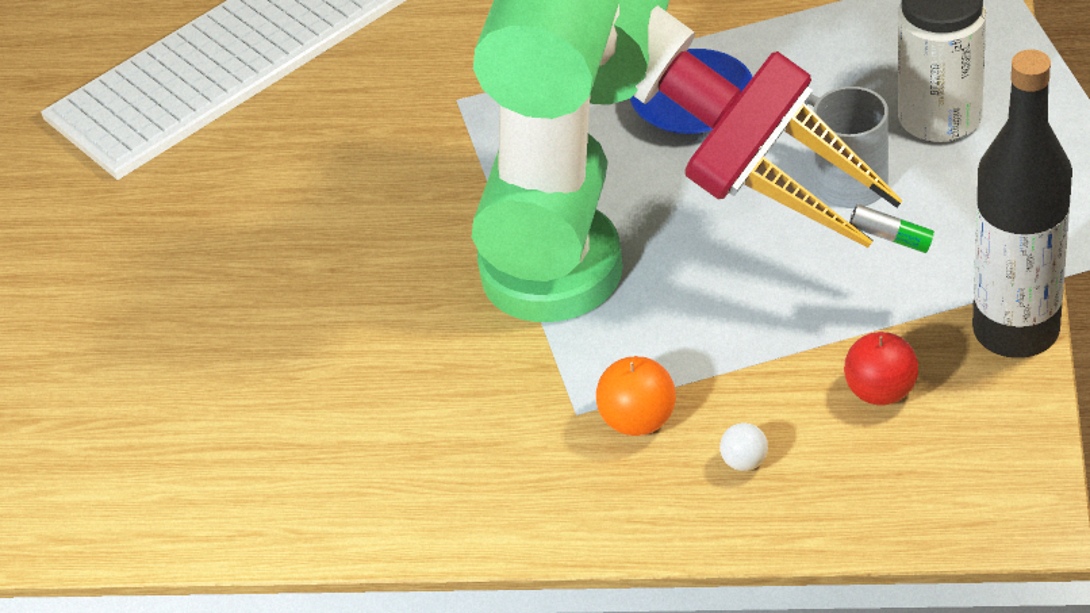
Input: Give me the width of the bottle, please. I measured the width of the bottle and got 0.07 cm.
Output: Roughly 0.07 metres. The 0.07 cm figure must have the wrong number or unit.
